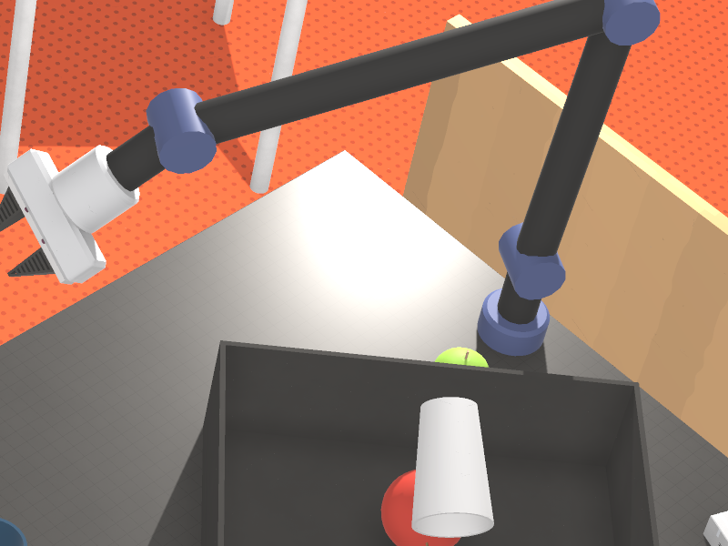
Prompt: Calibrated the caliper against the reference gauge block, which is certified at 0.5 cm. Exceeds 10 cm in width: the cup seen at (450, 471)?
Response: no

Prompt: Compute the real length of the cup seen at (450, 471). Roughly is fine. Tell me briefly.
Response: That's around 13 cm.

